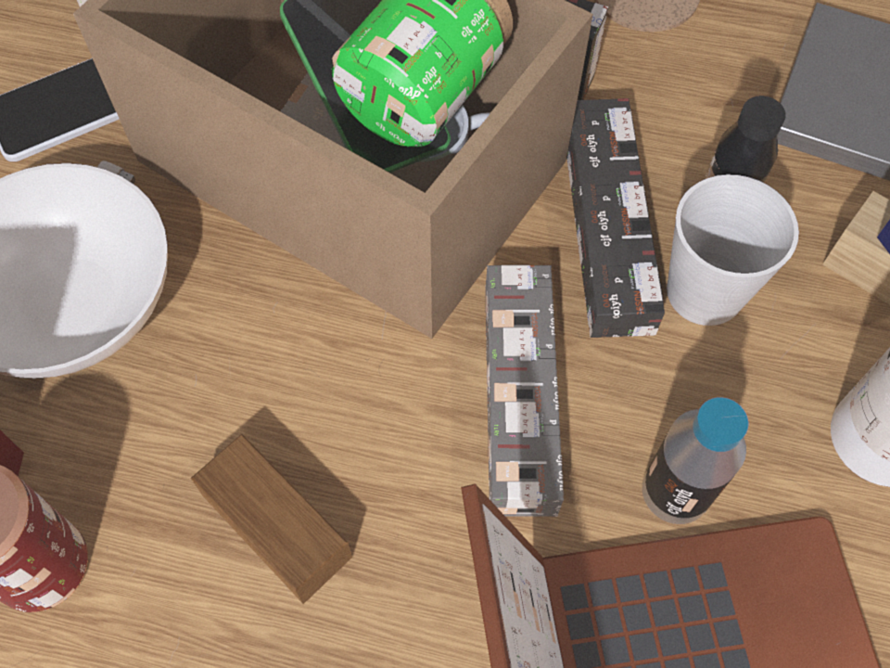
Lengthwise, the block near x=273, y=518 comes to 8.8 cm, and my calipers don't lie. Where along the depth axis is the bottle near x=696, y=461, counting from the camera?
48 cm
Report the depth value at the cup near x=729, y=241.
60.2 cm
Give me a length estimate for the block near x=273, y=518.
8.8 cm
